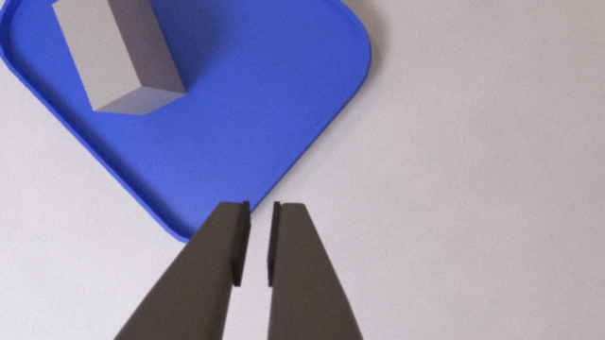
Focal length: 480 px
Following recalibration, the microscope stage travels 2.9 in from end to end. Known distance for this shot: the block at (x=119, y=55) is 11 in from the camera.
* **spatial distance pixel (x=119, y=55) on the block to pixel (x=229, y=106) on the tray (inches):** 3
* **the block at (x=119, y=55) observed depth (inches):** 11
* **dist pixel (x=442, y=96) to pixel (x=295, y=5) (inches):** 4.3
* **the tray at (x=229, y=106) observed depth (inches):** 12.7
